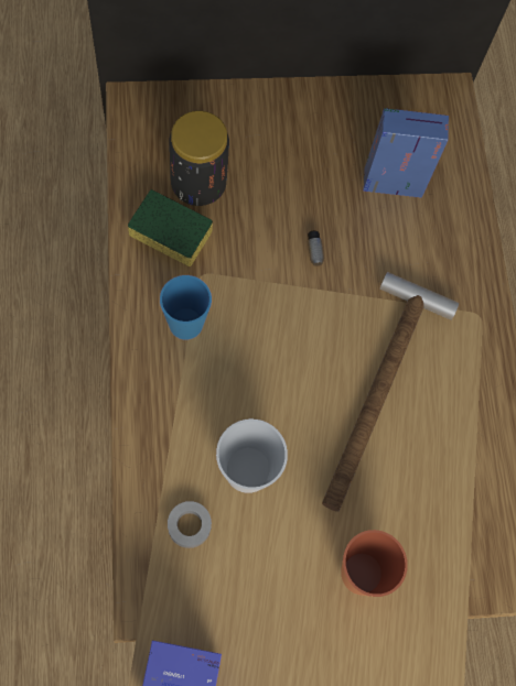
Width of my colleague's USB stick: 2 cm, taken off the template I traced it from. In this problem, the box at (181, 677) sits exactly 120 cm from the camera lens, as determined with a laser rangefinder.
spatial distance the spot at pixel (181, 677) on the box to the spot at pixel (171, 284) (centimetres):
50
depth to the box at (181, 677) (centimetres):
120
